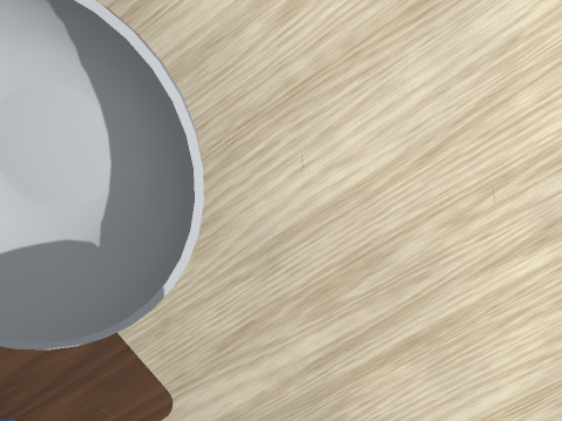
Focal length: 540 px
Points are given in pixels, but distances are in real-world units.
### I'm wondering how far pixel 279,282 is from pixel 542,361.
~132 millimeters

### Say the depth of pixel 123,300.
~202 millimeters

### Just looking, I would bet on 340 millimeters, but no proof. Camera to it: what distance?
~202 millimeters

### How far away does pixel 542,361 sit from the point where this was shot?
~259 millimeters

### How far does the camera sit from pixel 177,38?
~204 millimeters

